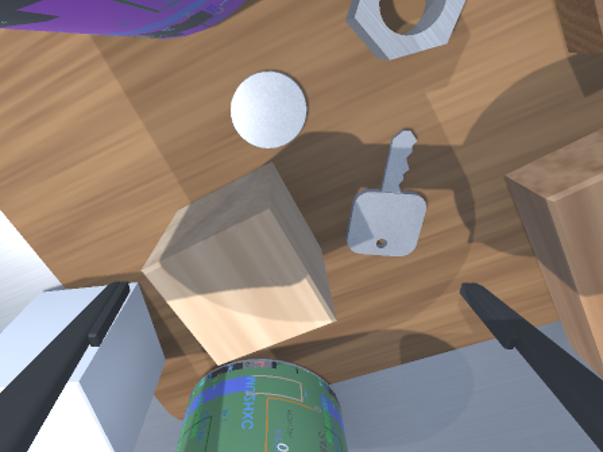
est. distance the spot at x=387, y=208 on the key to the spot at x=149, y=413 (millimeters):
158
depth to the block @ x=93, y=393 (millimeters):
105
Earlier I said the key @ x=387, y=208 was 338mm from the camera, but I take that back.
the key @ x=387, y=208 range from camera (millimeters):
127
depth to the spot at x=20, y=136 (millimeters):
108
